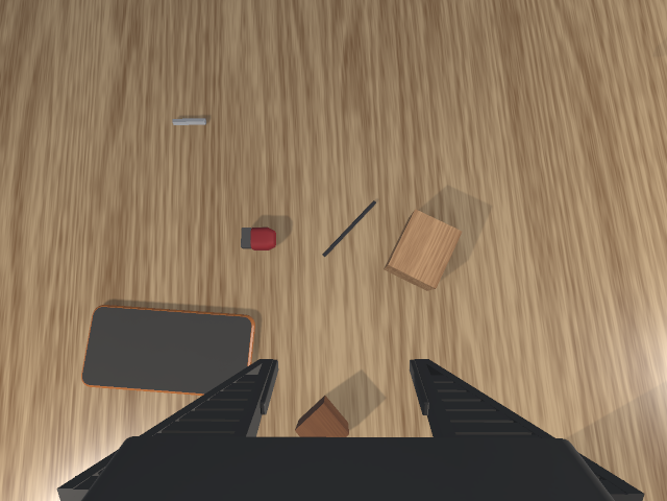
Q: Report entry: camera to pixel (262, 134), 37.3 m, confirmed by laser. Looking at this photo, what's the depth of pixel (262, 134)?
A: I think there's been a mix-up: it looks like 37.3 centimetres, not 37.3 m.
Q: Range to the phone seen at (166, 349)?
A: About 32.8 centimetres.
